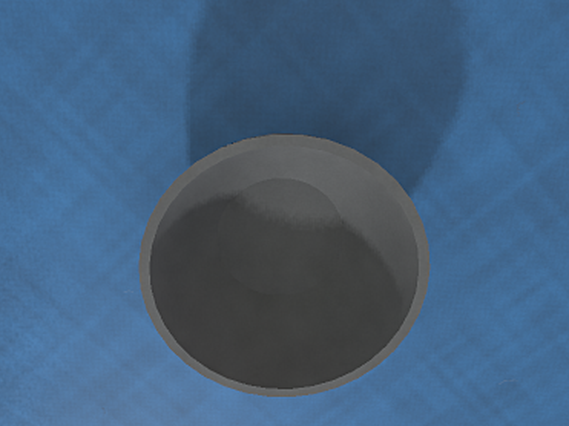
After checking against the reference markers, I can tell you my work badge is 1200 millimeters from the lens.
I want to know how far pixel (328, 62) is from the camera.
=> 171 millimeters.
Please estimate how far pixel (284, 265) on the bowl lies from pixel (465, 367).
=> 80 millimeters.
